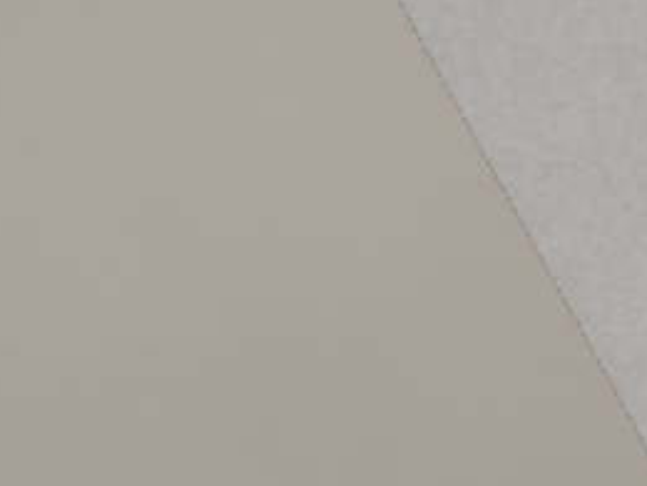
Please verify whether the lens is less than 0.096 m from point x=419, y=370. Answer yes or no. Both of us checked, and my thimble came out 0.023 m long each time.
yes
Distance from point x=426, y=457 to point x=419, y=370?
~0.009 m
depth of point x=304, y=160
~0.073 m
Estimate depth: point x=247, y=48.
~0.069 m
